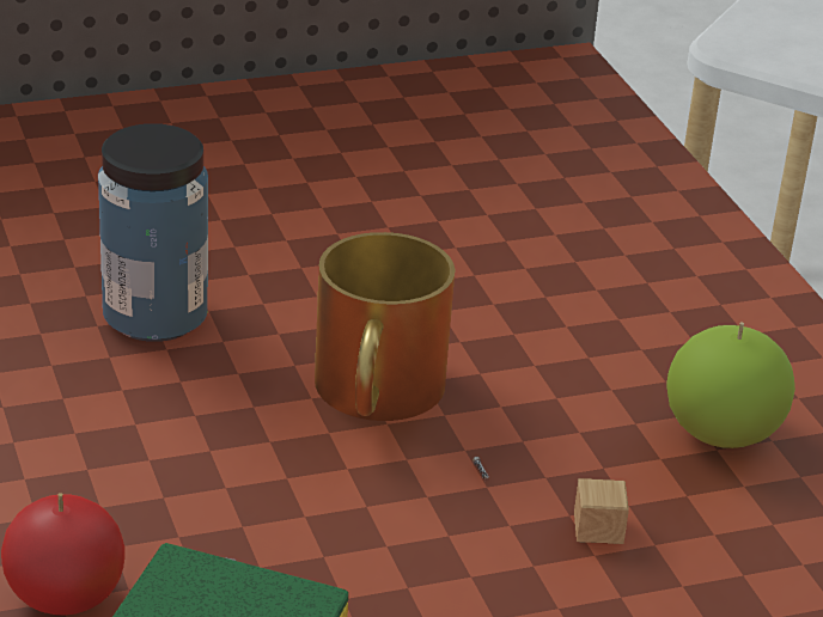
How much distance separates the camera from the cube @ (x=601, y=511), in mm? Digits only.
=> 1122
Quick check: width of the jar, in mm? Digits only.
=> 64
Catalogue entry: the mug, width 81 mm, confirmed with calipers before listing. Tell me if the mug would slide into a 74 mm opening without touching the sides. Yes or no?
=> no
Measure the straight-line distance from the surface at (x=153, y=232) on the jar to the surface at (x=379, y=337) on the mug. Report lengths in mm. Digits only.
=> 168
